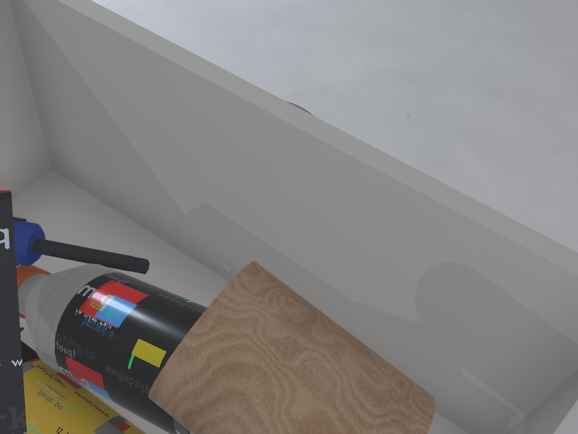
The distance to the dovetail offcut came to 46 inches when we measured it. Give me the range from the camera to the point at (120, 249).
17 inches.
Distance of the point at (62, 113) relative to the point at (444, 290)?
11 inches.
